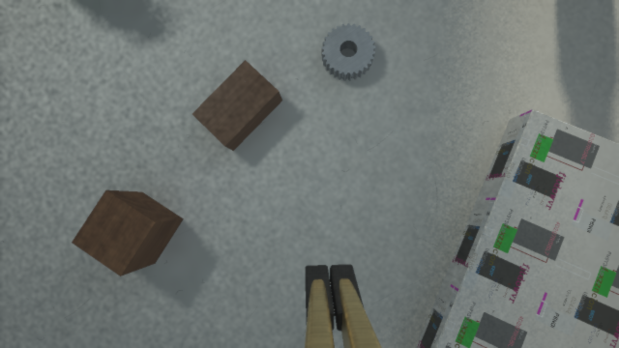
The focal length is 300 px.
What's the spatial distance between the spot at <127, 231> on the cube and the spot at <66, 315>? 4.2 inches.
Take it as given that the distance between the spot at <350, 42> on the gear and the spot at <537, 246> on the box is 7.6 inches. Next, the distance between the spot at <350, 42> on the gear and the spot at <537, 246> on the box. 7.6 inches.
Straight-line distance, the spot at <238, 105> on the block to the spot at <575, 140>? 9.2 inches.
